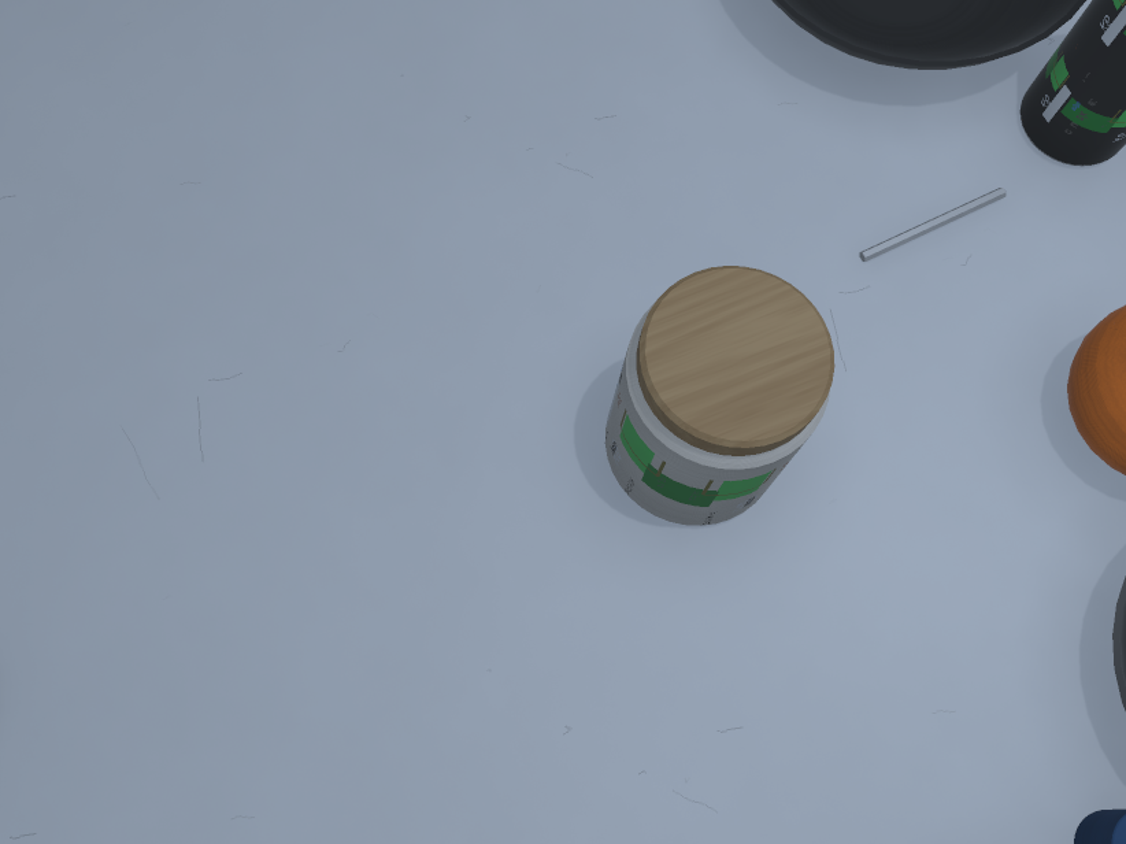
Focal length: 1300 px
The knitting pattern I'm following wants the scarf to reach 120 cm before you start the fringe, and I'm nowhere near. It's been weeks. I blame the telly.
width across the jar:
7.7 cm
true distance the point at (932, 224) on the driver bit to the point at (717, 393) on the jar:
21.3 cm
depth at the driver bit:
62.5 cm
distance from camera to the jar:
47.8 cm
